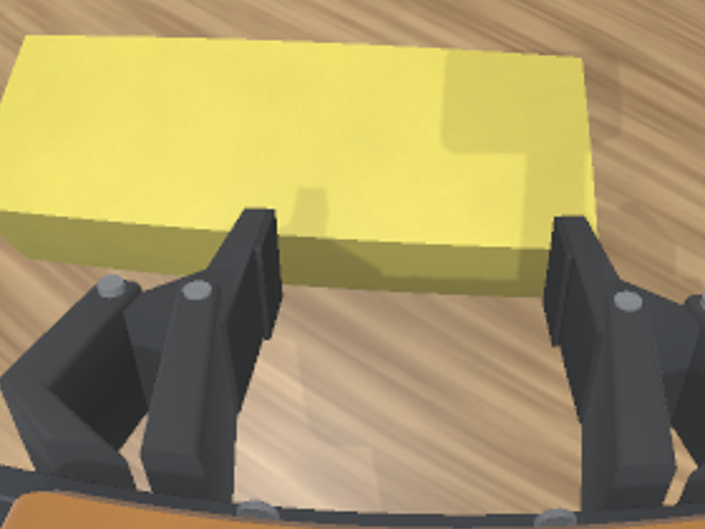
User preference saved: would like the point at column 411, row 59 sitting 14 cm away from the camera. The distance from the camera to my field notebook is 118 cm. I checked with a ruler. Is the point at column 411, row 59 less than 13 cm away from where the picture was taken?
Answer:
no
